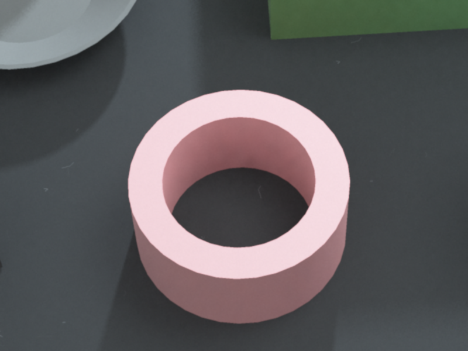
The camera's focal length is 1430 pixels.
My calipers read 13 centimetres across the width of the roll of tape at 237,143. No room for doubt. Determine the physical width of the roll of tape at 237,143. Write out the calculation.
Real span ~ 13.0 cm (from the question)
There's nothing to calculate: the width is 13.0 cm.
